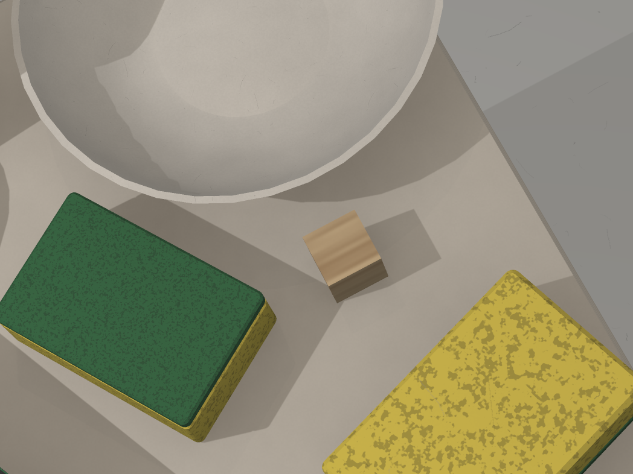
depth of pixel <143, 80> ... 884 mm
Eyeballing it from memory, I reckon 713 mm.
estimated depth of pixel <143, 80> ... 884 mm
